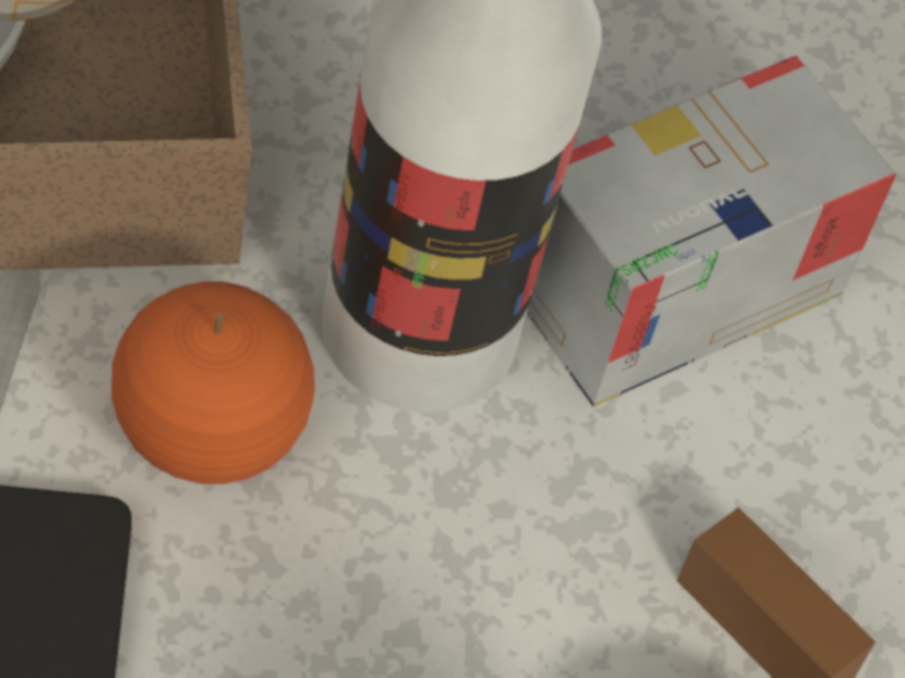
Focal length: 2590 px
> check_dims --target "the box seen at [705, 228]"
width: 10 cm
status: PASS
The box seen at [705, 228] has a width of 10 cm.
